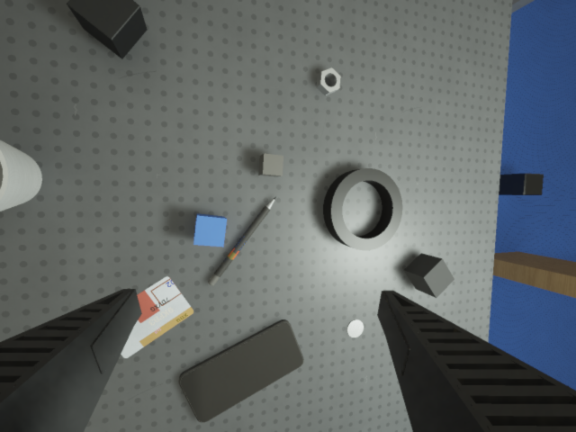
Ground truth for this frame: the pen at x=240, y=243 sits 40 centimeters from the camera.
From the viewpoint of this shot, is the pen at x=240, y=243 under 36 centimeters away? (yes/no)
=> no
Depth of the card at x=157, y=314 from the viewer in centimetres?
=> 38.2
